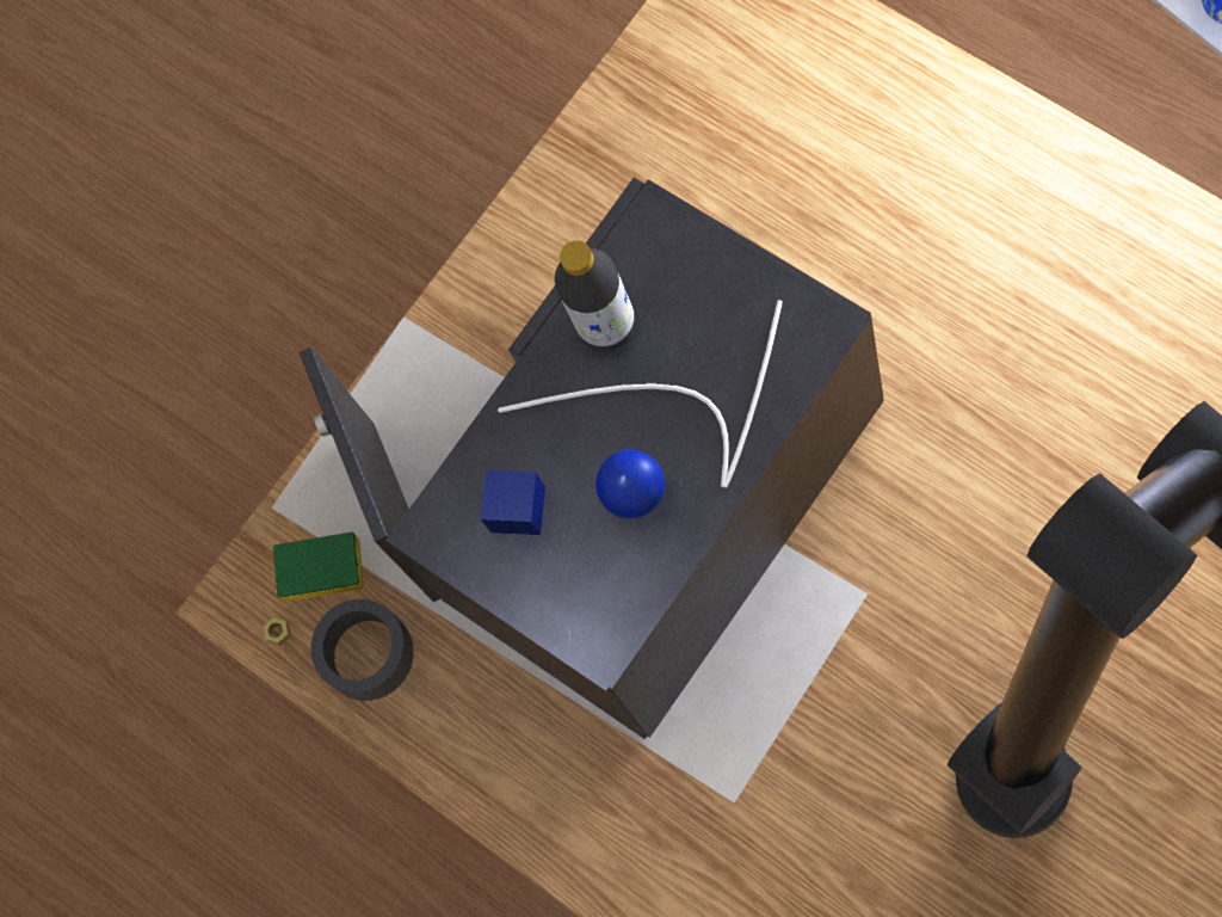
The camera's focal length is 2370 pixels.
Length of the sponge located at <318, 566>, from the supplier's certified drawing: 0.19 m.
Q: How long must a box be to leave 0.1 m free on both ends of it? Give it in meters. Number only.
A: 0.39
